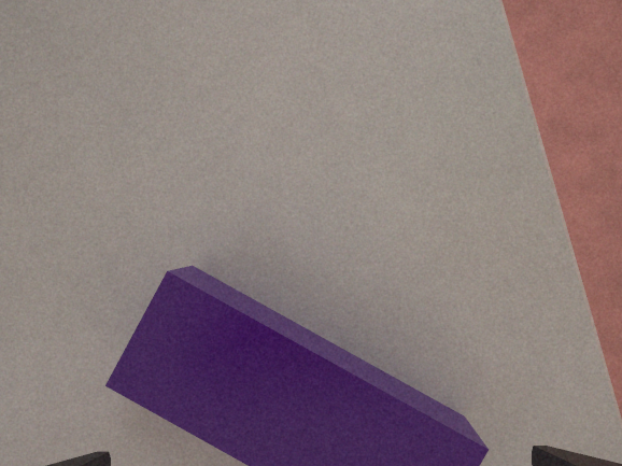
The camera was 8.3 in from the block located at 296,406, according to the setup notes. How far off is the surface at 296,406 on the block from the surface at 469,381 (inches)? 3.5 in.
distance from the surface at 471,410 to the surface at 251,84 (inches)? 7.4 in.
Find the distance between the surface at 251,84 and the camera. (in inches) 9.9 in.
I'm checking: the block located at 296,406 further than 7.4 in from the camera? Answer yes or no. Yes.
